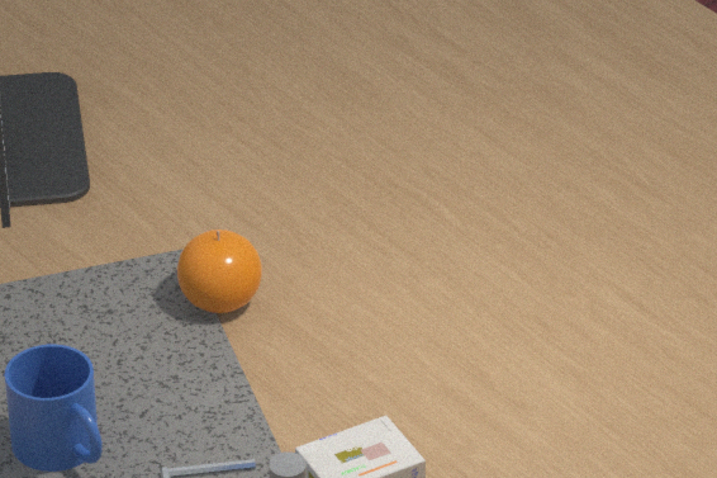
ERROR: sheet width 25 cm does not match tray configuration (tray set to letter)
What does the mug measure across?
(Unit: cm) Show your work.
Depth ≈ 246.9 cm
Endpoints: (7, 413), (95, 402)
Apparent size = √((95 - 7)² + (413 - 402)²) = 89 px
Focal length ≈ 2870 px
Real size = depth · apparent size / focal length = 246.9 · 89 / 2870 = 7.7 cm
